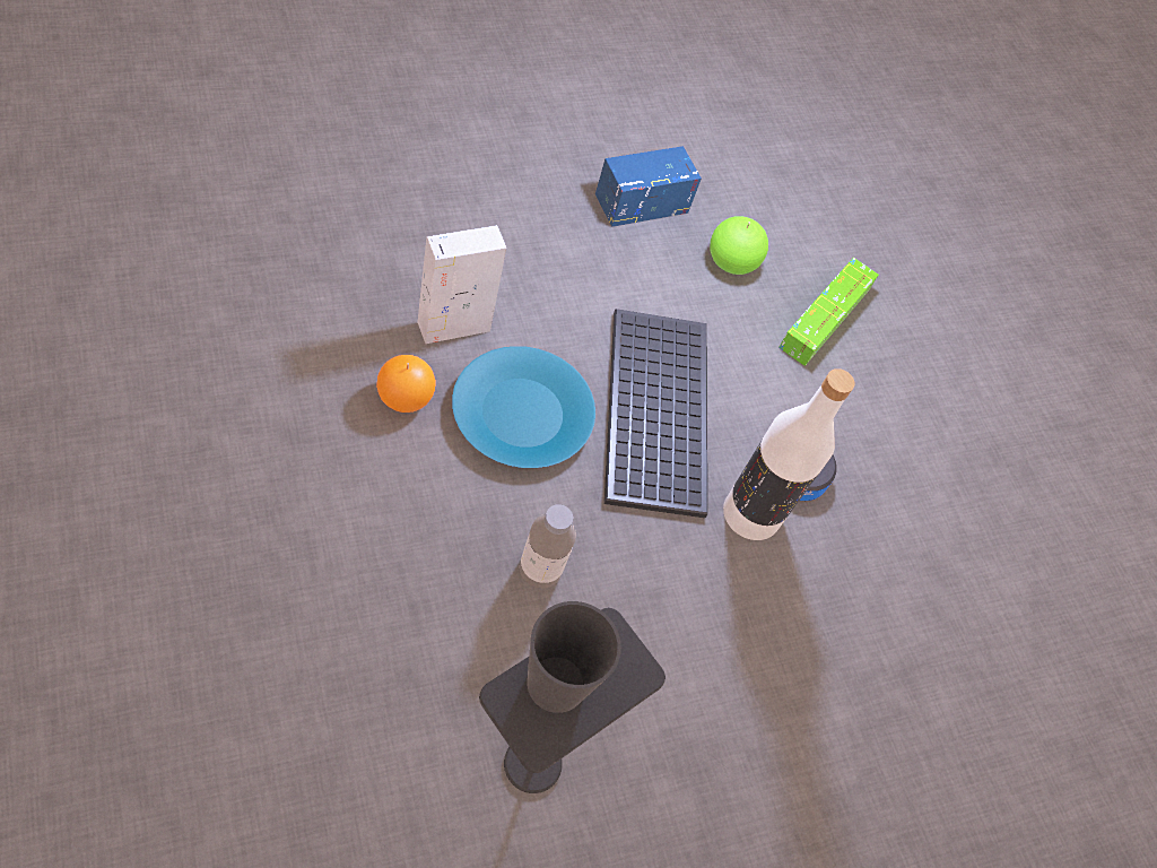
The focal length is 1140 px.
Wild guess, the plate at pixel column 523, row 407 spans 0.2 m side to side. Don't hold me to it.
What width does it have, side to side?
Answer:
0.18 m
